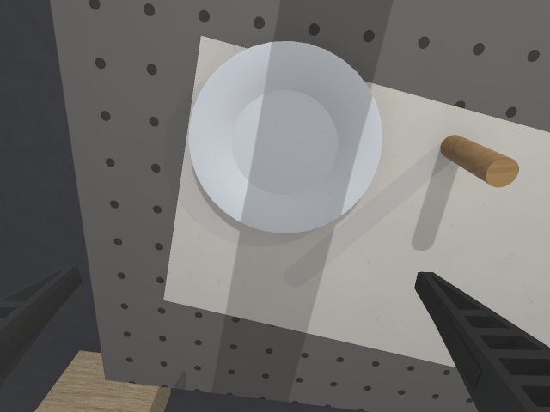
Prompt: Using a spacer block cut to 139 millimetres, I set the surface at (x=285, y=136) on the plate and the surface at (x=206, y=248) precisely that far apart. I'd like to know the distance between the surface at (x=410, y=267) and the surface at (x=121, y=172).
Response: 294 millimetres

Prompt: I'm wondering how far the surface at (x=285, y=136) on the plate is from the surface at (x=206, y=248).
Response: 139 millimetres

